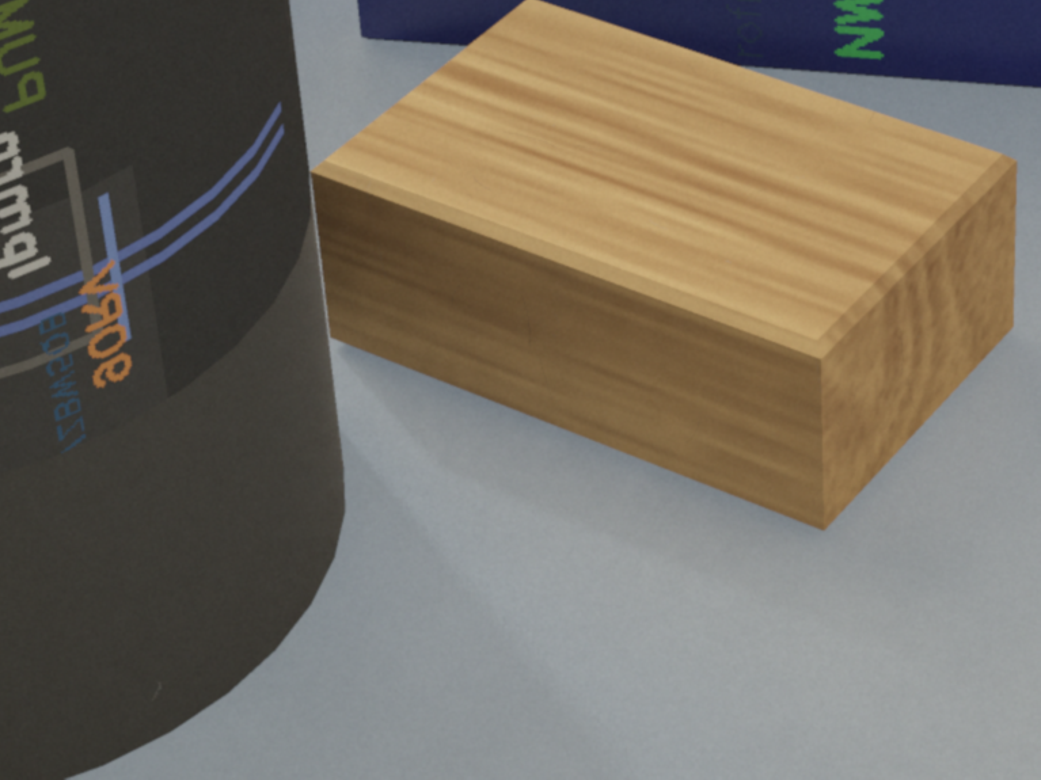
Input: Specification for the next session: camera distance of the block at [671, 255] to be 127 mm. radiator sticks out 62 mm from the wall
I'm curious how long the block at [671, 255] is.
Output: about 74 mm
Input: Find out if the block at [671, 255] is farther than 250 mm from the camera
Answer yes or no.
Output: yes
